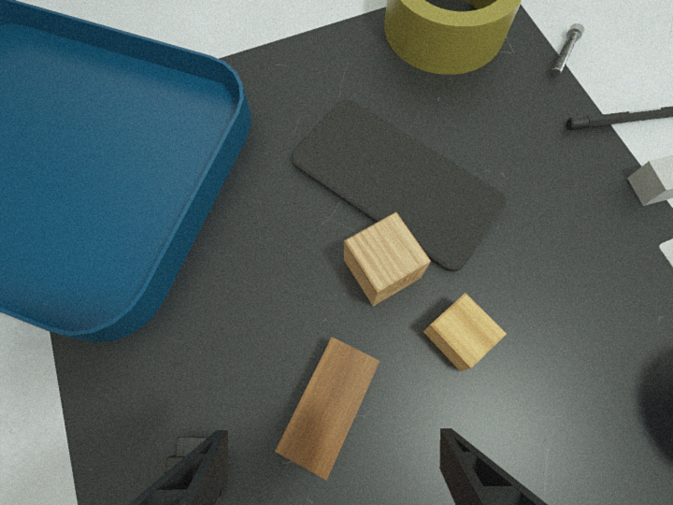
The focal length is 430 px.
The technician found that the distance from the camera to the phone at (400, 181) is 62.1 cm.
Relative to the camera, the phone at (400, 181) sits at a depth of 62.1 cm.
